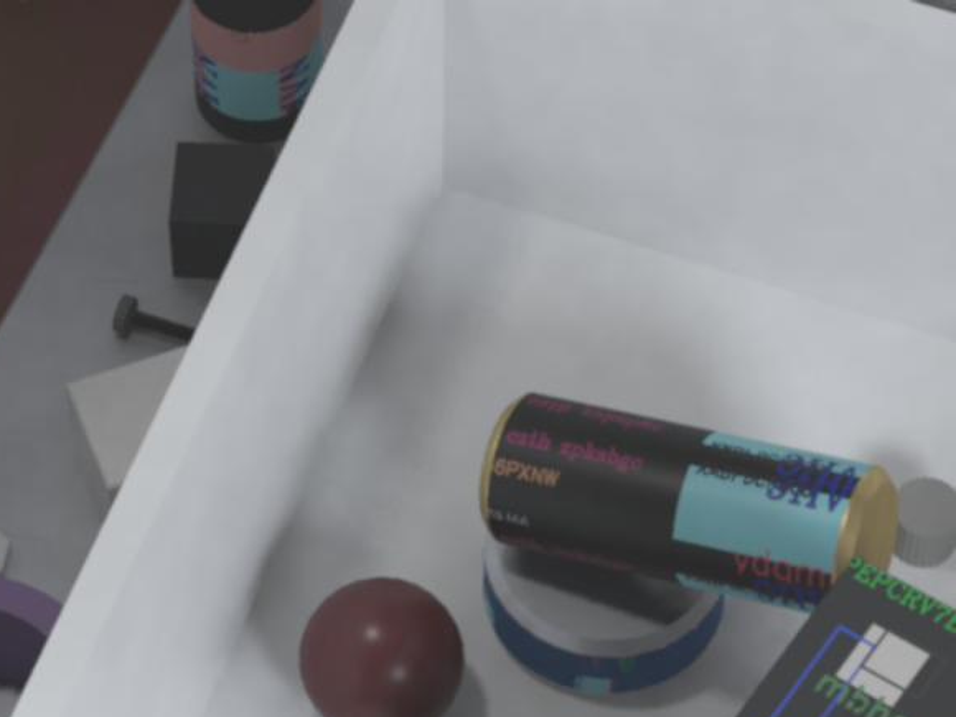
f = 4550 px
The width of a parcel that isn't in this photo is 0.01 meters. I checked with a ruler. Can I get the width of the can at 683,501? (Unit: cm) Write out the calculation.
Distance ≈ 152.2 cm
Endpoints: (671, 583), (704, 429)
Span in the image = sqrt((704 - 671)^2 + (583 - 429)^2) = 157 px
Actual span = distance * span in the image / focal length = 152.2 * 157 / 4550 = 5.3 cm
